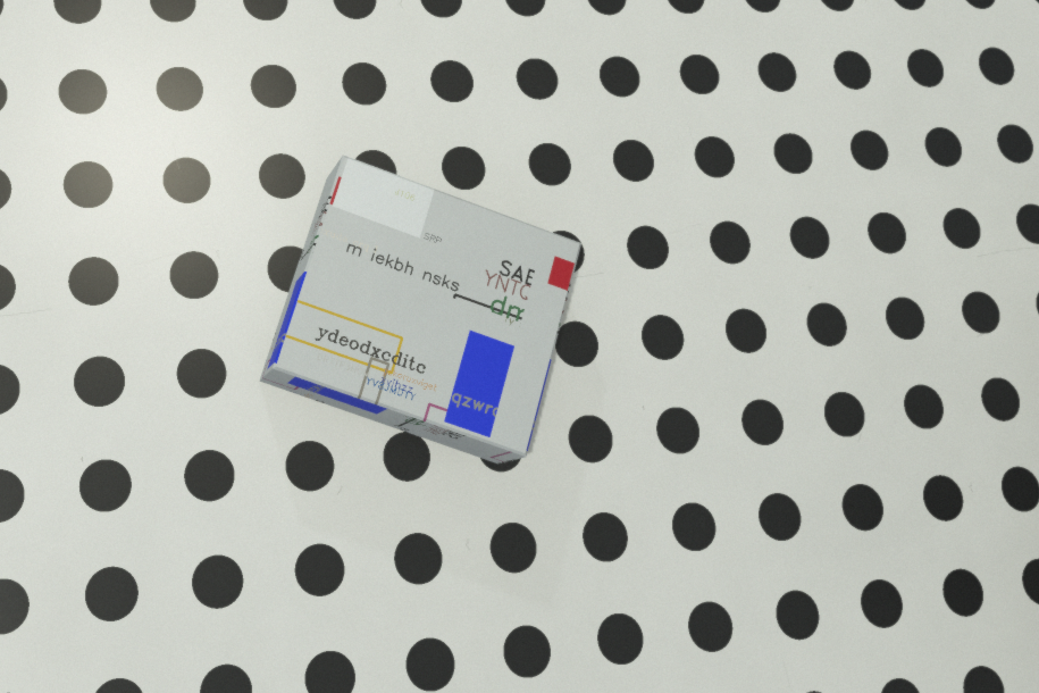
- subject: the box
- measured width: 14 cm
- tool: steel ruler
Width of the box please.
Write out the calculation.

Physical size = 14.0 cm (your figure)
Answer: 14.0 cm
